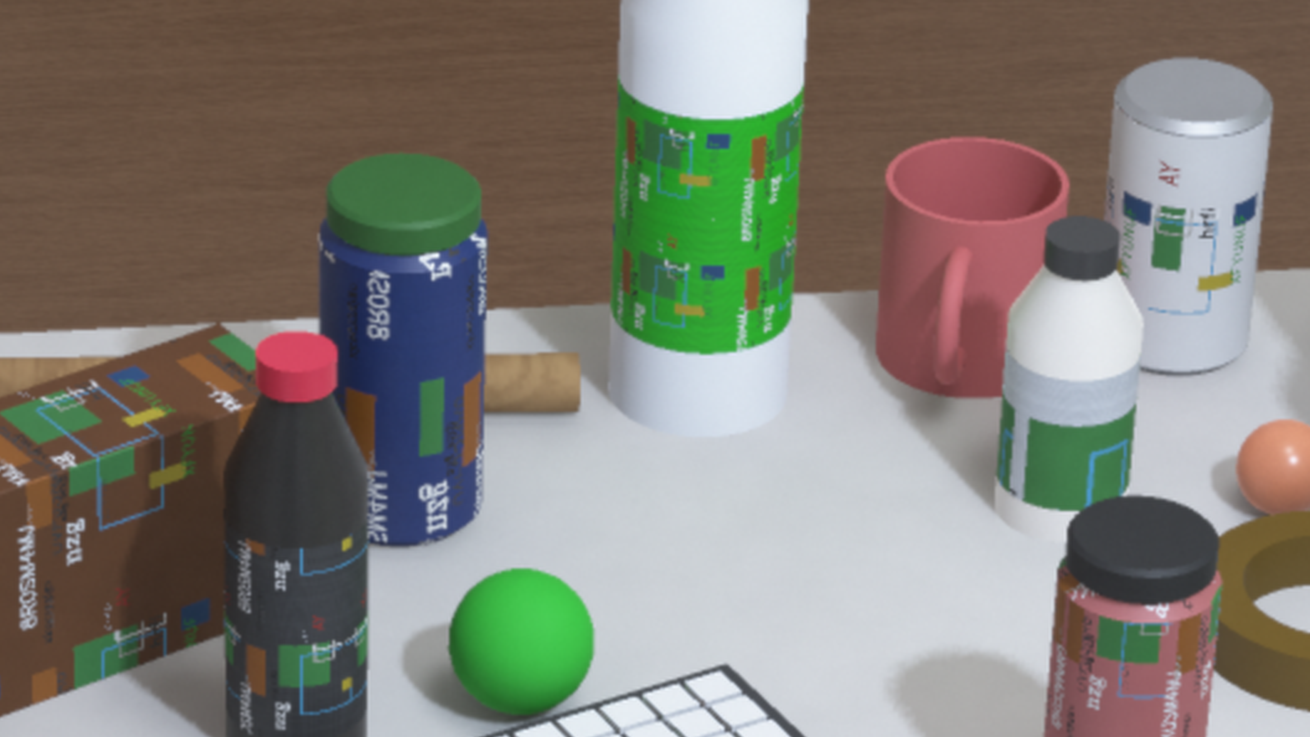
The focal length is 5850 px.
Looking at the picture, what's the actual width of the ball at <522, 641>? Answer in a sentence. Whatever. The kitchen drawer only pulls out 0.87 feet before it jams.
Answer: The width of the ball at <522, 641> is 0.2 feet.
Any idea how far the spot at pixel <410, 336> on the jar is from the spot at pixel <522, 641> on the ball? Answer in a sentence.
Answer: The straight-line distance between the spot at pixel <410, 336> on the jar and the spot at pixel <522, 641> on the ball is 0.5 feet.
